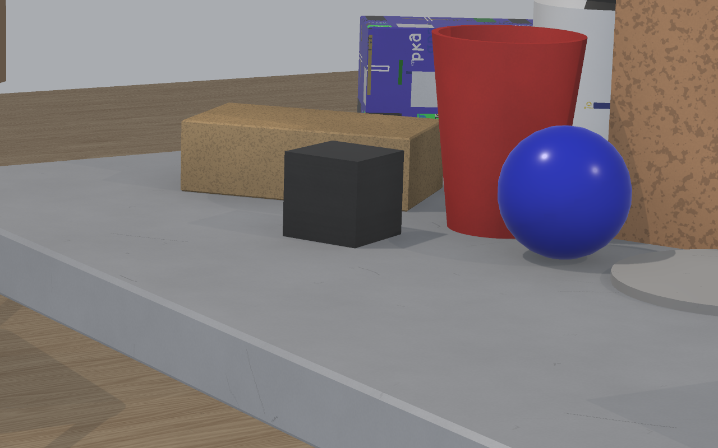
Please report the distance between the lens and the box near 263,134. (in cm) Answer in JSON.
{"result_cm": 100.3}
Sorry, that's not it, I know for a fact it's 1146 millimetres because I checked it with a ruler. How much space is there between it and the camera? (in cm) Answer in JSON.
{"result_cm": 114.6}
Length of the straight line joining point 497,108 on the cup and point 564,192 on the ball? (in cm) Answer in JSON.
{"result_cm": 7.6}
